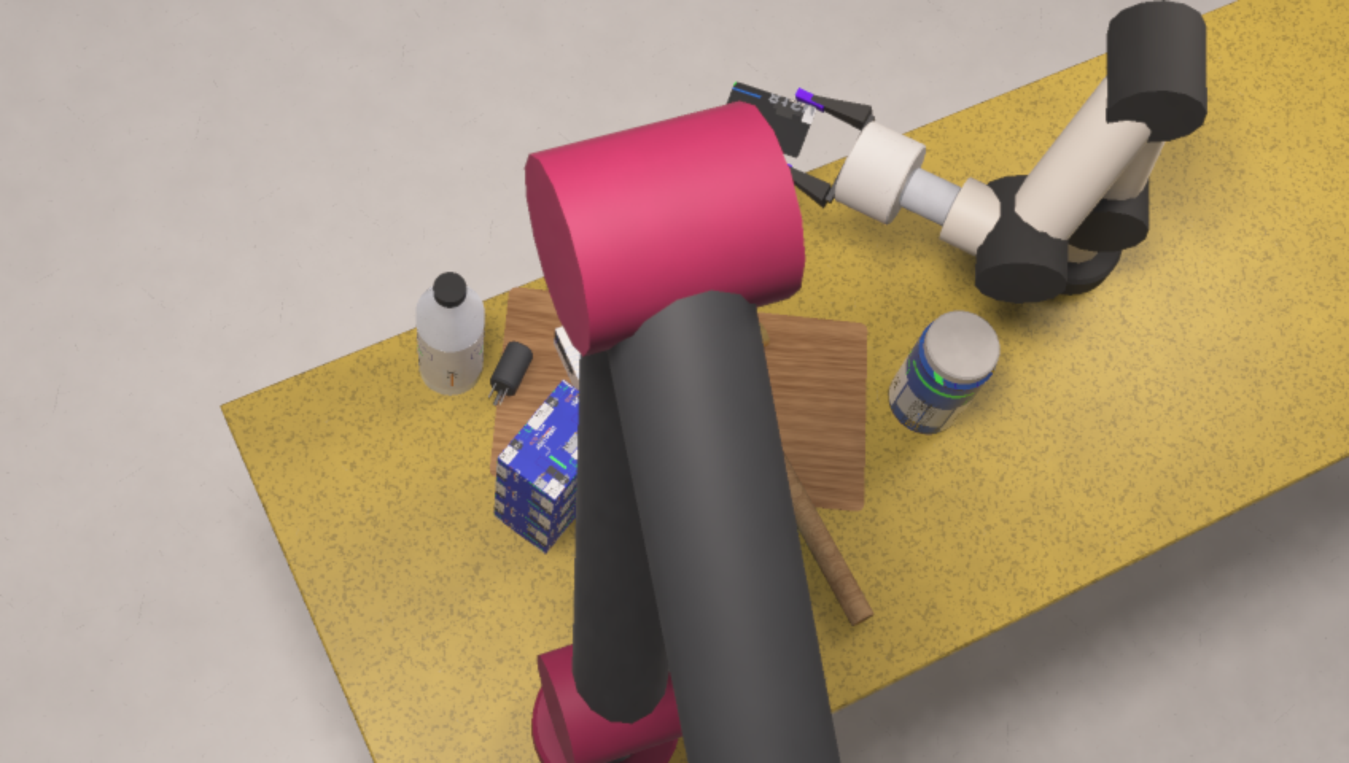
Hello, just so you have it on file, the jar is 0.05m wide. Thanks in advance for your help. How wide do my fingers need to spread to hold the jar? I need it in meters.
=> 0.05m
